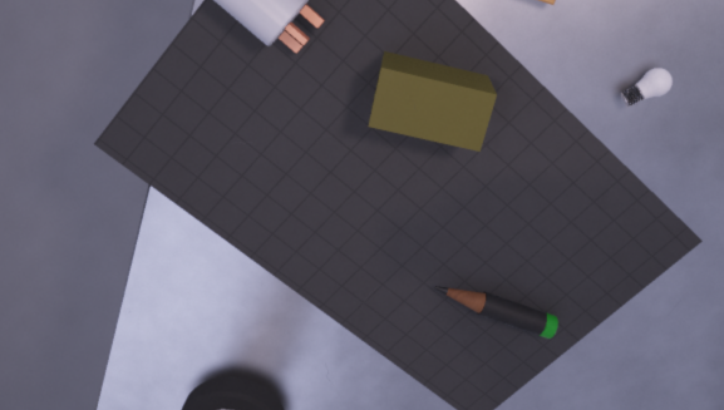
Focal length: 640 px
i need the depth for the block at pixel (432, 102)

39.6 centimeters

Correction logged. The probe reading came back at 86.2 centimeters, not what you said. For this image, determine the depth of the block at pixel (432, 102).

86.2 centimeters

